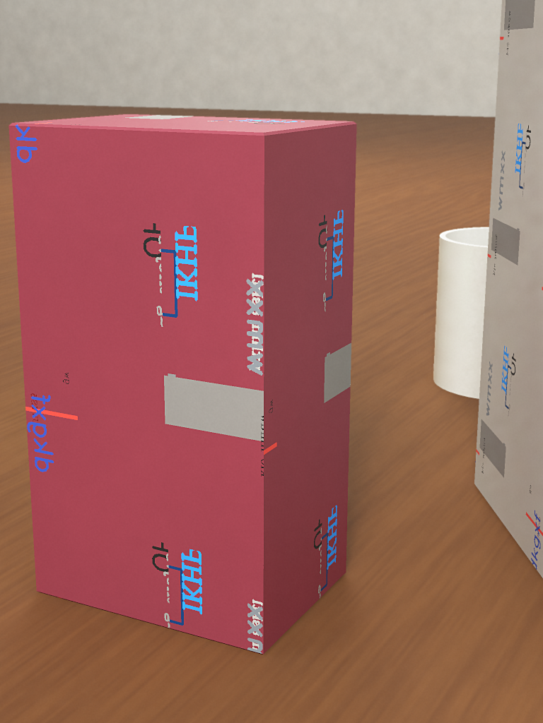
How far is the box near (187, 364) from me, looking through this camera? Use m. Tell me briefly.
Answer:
Roughly 0.338 metres from the viewpoint.
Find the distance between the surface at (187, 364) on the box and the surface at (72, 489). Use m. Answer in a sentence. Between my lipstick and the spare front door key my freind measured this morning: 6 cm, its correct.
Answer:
They're about 0.069 metres apart.
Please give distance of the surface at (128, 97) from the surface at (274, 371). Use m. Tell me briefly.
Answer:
Somewhere around 4.002 metres.
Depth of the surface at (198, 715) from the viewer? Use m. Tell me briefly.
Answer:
0.32 metres or so.
